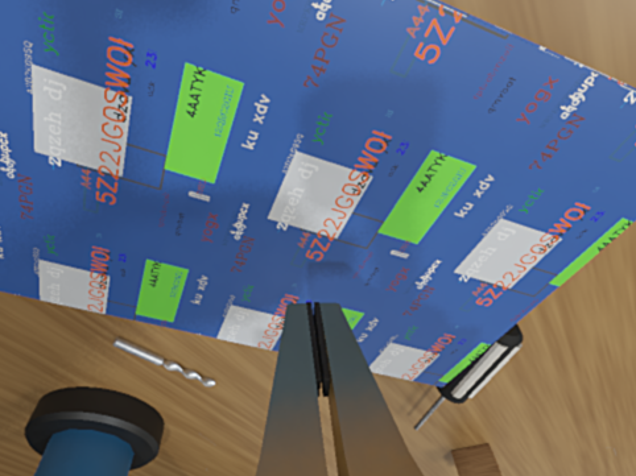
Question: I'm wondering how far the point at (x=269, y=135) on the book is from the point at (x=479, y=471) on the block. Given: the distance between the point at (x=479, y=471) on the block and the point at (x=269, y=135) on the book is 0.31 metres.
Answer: 0.31 metres

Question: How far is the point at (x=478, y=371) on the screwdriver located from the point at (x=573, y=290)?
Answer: 0.061 metres

